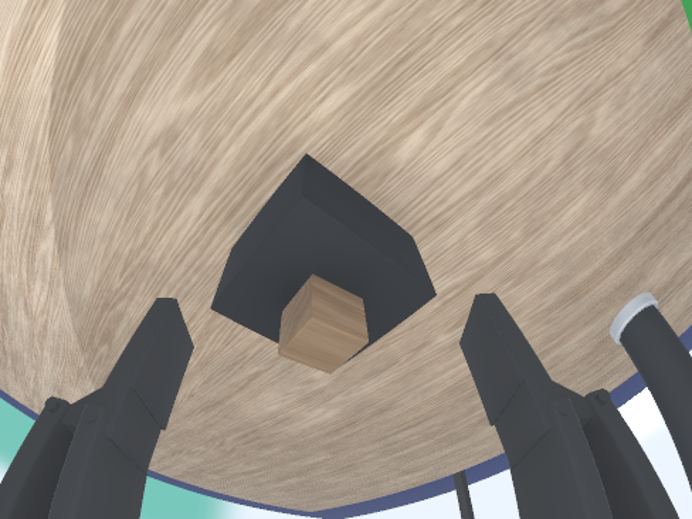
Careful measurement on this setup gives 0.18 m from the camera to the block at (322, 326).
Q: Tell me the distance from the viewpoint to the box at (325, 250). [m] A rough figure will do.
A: 0.2 m
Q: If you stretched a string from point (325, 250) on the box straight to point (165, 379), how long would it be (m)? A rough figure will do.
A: 0.12 m
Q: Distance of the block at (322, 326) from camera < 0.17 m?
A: No
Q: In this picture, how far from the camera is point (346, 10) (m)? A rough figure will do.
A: 0.18 m
